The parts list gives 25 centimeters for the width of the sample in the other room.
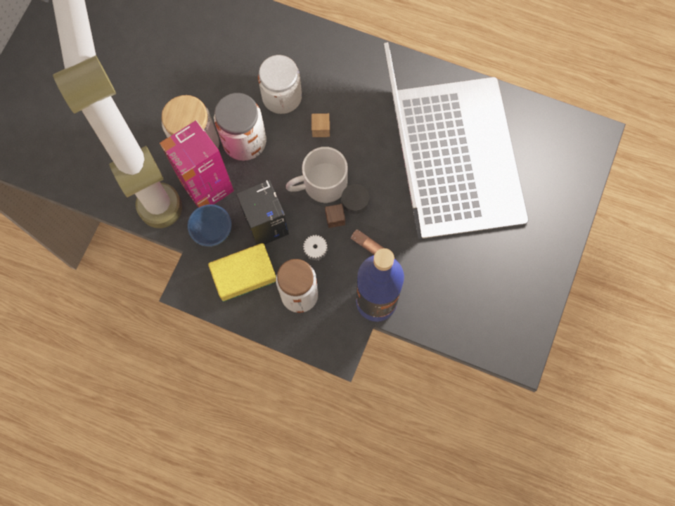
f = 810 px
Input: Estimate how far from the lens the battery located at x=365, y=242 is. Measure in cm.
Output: About 152 centimeters
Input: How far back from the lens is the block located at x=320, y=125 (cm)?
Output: About 158 centimeters
